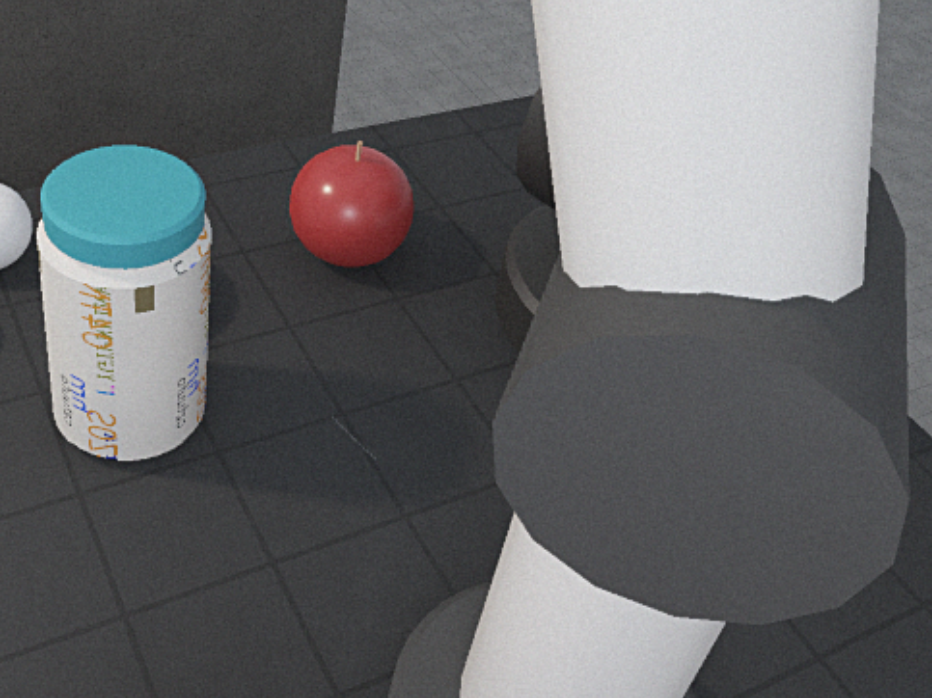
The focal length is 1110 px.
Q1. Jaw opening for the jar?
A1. 0.06 metres

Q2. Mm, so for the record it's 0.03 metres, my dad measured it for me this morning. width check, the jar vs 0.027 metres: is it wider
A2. yes

